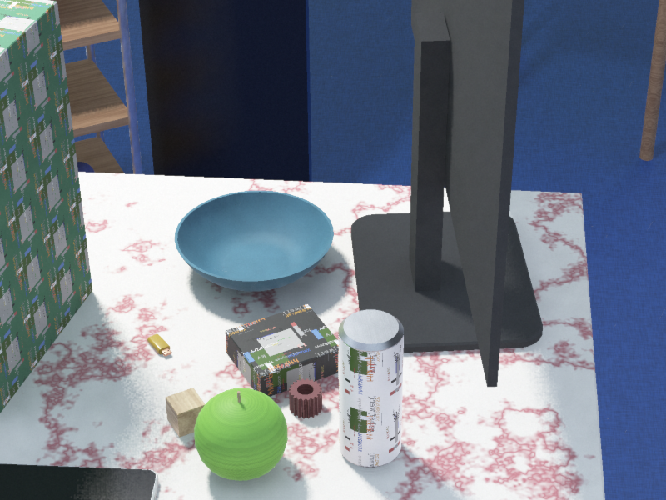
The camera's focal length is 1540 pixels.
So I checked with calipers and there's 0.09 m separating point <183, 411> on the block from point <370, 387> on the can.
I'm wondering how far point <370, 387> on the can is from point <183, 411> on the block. 0.09 m
